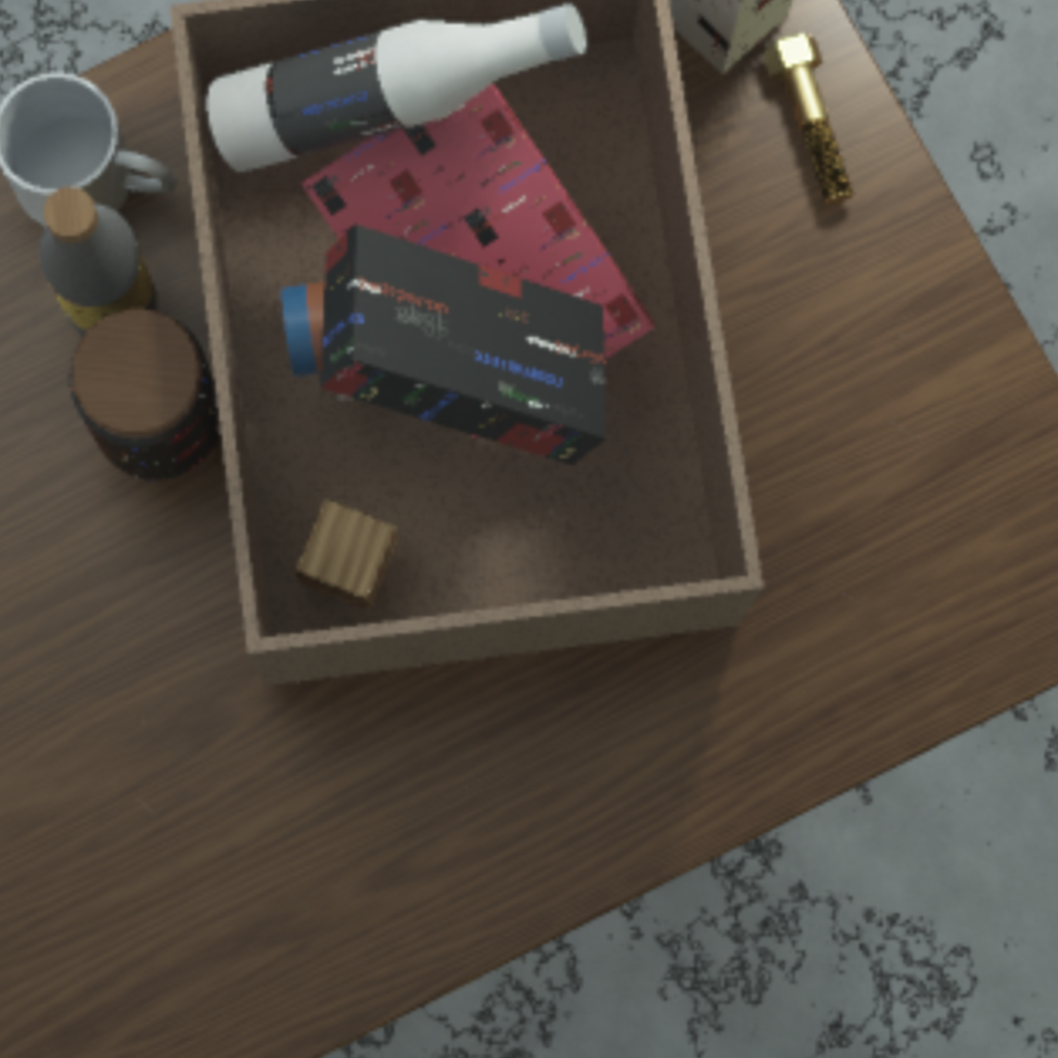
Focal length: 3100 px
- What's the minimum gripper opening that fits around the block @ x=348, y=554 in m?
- 0.05 metres
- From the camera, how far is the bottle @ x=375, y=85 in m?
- 1.85 metres
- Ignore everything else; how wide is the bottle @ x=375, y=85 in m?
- 0.06 metres
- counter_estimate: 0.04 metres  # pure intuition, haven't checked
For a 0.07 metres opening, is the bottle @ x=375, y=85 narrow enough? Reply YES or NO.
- YES
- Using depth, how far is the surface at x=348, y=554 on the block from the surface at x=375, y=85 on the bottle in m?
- 0.3 metres
